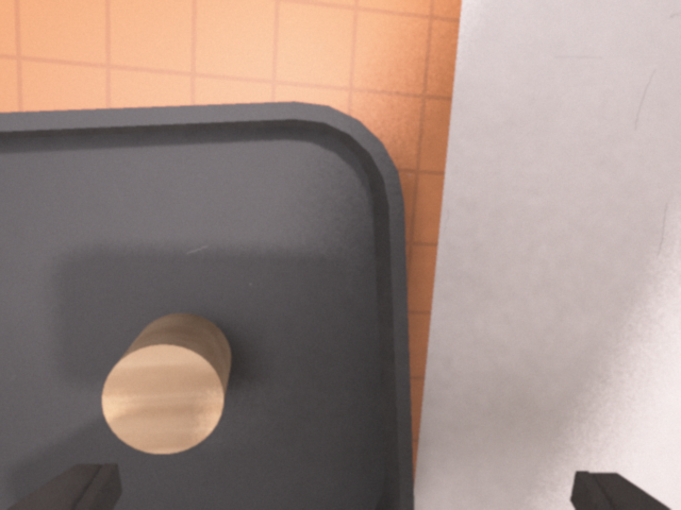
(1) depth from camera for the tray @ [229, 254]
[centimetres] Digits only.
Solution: 16.2
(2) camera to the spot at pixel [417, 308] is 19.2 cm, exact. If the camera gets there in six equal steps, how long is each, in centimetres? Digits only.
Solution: 3.2
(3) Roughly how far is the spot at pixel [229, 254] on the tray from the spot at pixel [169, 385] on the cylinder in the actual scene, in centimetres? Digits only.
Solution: 5
